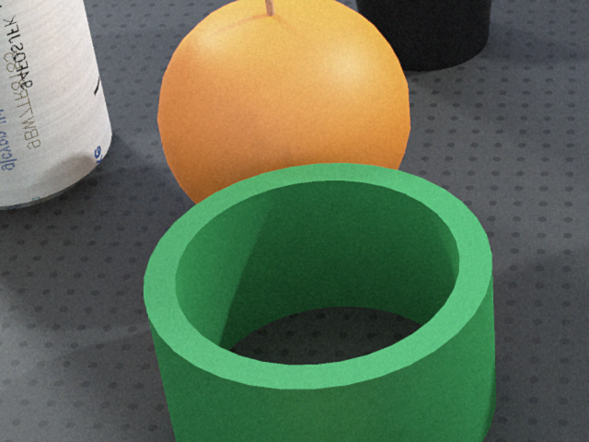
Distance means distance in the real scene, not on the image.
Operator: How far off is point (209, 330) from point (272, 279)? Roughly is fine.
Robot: Roughly 3 centimetres.
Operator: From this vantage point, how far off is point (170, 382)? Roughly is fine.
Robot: I'd estimate 39 centimetres.
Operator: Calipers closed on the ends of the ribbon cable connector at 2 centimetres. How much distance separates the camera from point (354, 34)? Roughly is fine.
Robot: Estimated at 45 centimetres.
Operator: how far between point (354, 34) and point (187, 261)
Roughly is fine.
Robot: Roughly 9 centimetres in a straight line.
